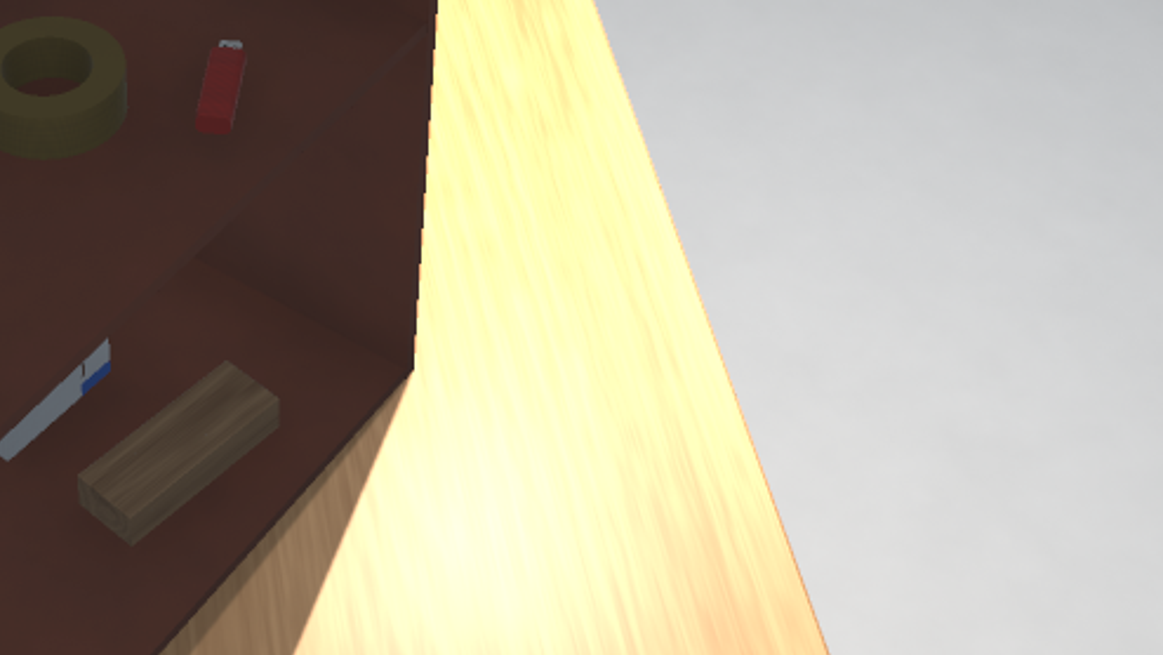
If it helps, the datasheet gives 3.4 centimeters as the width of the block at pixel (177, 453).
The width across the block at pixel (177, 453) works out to 3.4 centimeters.
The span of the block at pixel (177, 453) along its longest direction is 8.7 centimeters.
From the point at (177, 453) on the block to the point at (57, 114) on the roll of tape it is 19.3 centimeters.
